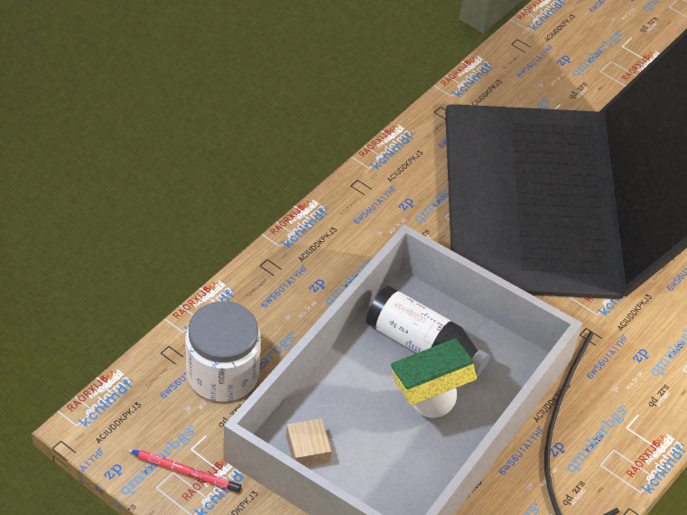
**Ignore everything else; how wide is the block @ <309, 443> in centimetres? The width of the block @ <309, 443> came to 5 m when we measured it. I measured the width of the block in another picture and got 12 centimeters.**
It looks closer to 5 centimeters, so I'd double-check that 5 m.

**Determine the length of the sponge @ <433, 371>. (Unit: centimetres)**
9 centimeters

